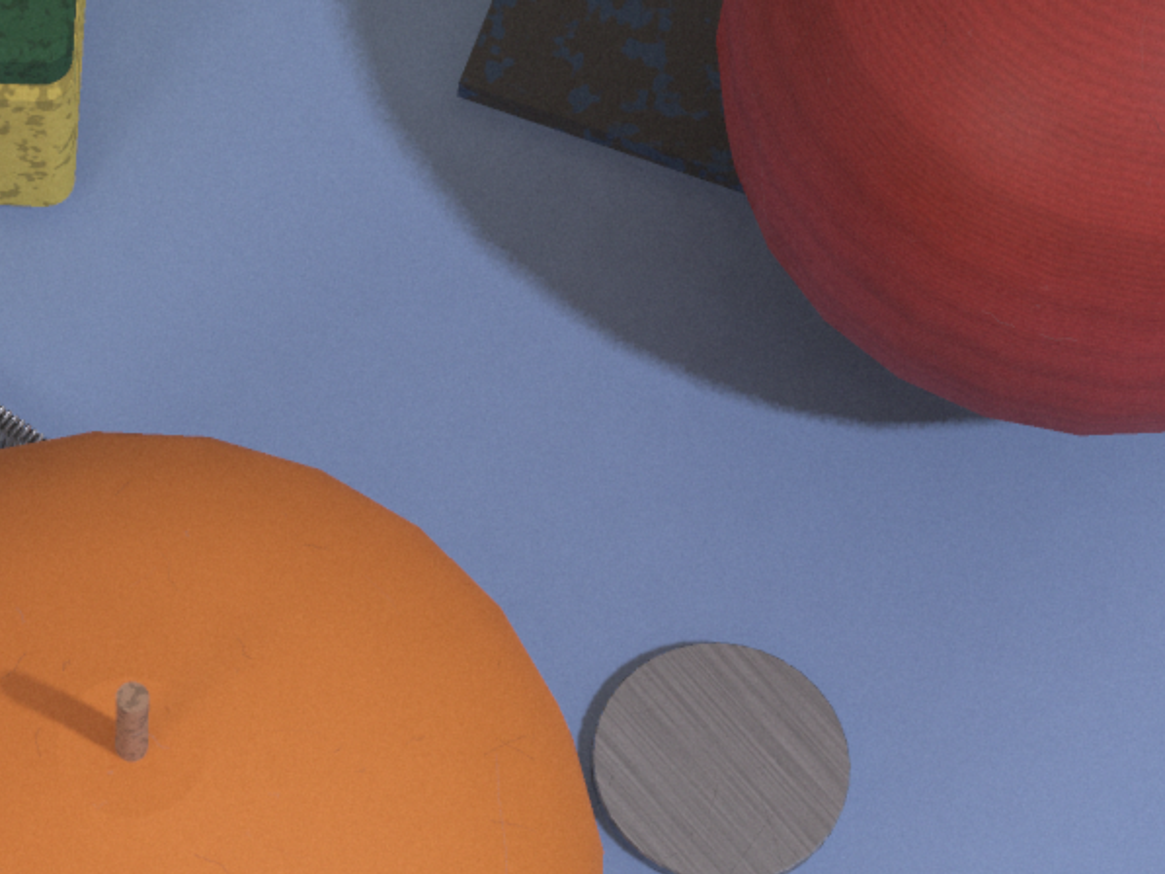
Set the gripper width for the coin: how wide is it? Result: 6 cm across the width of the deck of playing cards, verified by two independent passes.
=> 2.5 cm
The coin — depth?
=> 39.1 cm
